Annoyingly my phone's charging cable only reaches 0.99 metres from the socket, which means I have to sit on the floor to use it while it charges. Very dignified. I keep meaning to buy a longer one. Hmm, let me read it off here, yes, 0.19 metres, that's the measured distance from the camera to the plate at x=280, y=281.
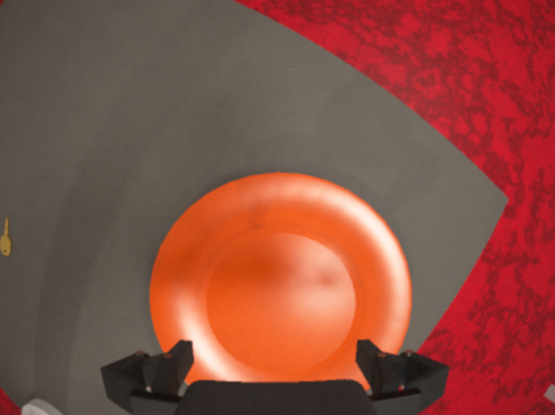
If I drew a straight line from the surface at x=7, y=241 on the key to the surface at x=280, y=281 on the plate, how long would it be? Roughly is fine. It comes to 0.25 metres.
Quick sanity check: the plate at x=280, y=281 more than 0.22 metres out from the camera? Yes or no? no
